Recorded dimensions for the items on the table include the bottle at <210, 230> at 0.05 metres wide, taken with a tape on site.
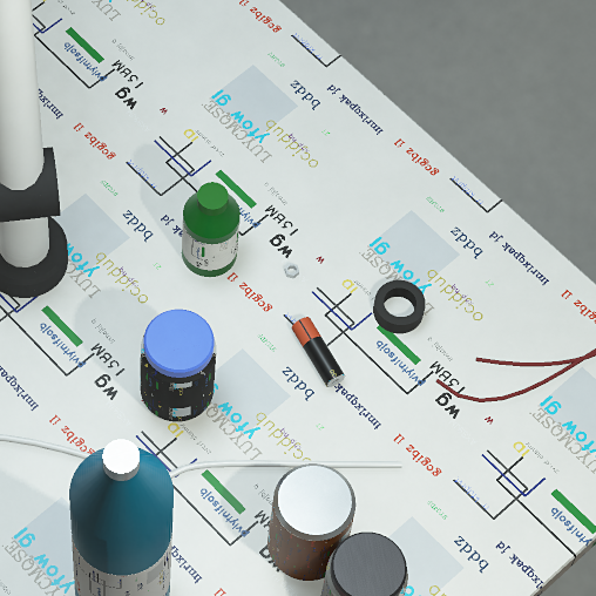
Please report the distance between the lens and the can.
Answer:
Approx. 1.92 metres
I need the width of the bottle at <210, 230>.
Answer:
0.05 metres
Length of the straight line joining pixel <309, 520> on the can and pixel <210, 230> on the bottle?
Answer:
Approx. 0.29 metres
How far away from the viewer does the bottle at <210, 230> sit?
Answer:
Approx. 2.08 metres
